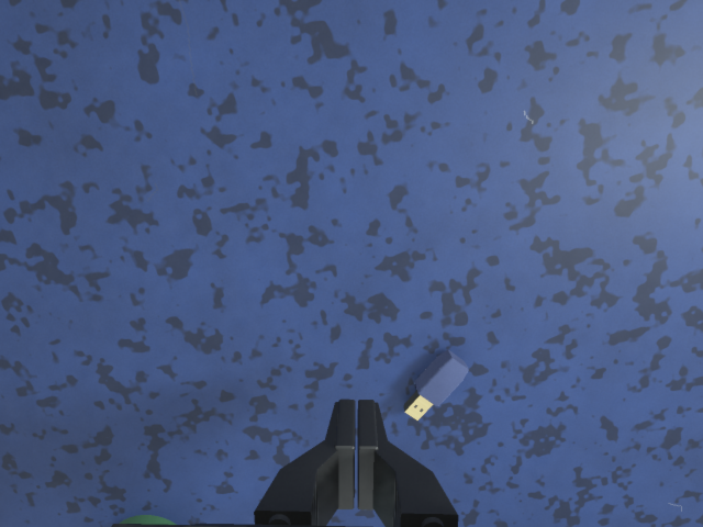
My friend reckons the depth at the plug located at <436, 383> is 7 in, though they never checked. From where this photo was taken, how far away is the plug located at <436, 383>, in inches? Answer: 6.5 in
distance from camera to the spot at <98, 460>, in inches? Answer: 7.3 in
